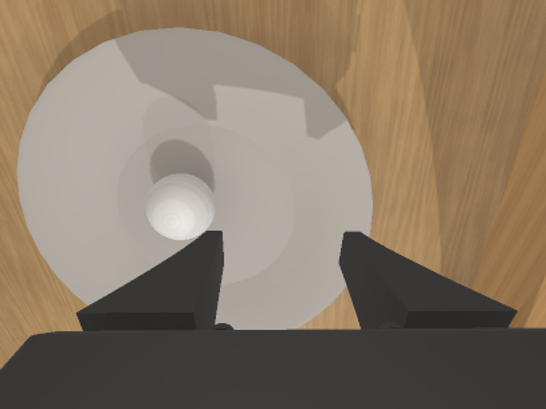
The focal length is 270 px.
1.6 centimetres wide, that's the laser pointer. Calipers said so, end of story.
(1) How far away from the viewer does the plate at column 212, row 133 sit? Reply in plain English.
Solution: The distance between the lens and the plate at column 212, row 133 is 16.2 centimetres.
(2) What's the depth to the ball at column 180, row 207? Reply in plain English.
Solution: The distance between the lens and the ball at column 180, row 207 is 14 centimetres.
